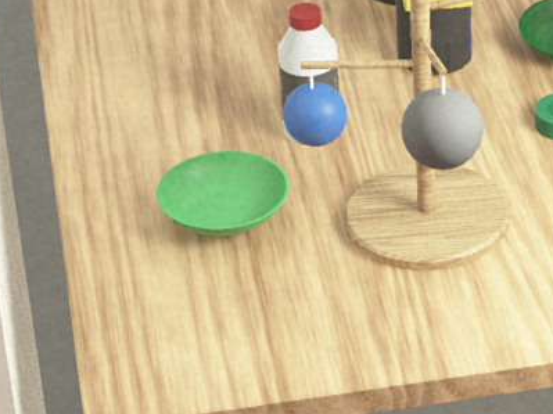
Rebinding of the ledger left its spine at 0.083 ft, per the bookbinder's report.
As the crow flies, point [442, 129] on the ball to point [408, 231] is 1 ft.
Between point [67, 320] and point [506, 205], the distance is 5 ft.
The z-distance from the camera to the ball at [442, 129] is 7 ft.
